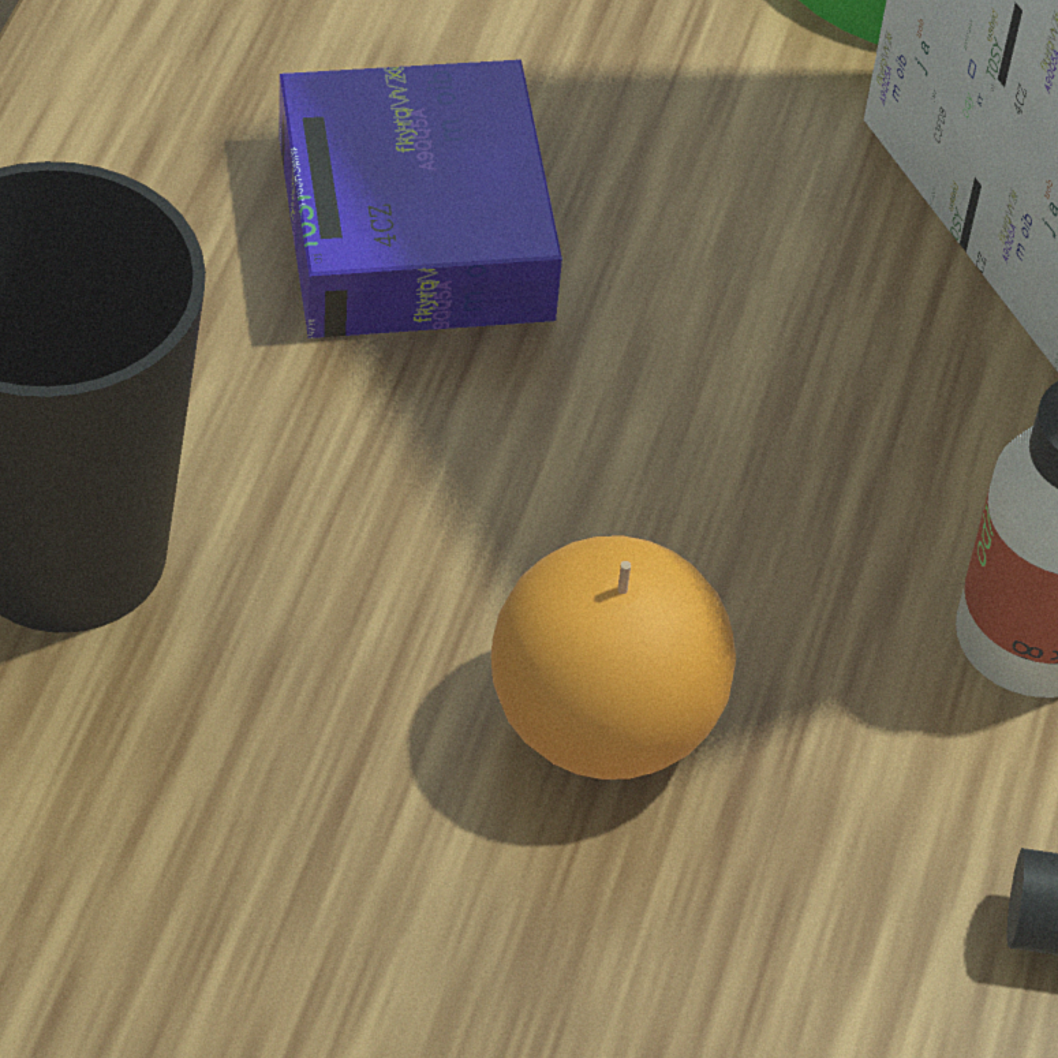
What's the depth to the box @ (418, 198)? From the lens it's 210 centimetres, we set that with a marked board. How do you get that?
Distance ≈ 210.0 cm (your figure)
So the depth is 210.0 cm.
